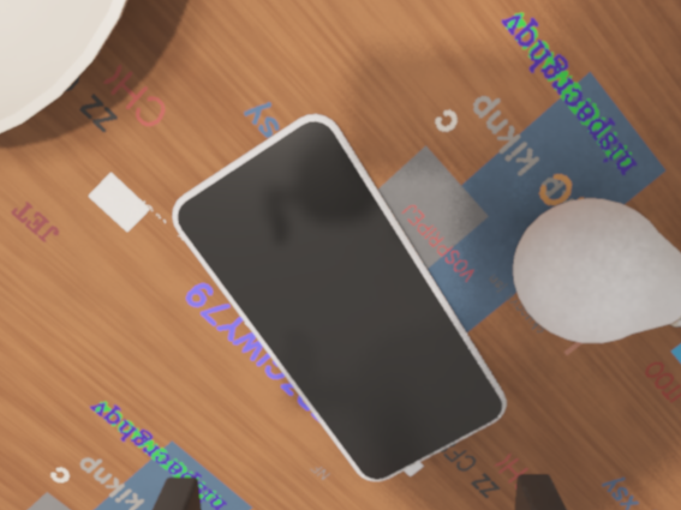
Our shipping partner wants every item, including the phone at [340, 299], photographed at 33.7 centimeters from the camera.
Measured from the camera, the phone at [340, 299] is 22.6 centimeters away.
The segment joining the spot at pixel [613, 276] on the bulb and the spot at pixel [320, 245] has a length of 10.2 centimeters.
